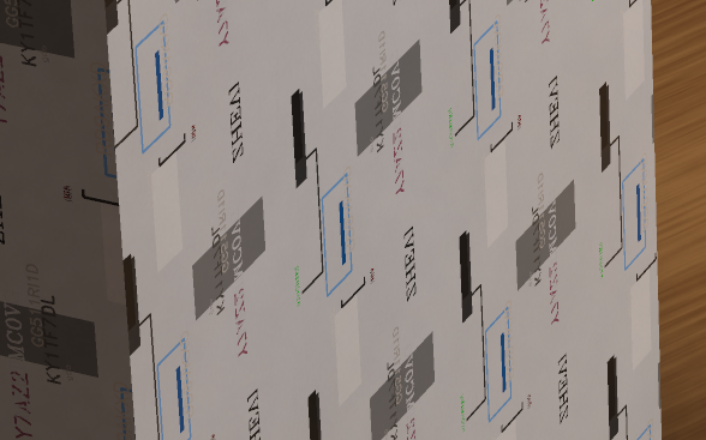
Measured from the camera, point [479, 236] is 1294 millimetres away.
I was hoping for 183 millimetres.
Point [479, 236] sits 1294 millimetres from the camera.
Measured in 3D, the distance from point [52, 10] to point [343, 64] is 99 millimetres.
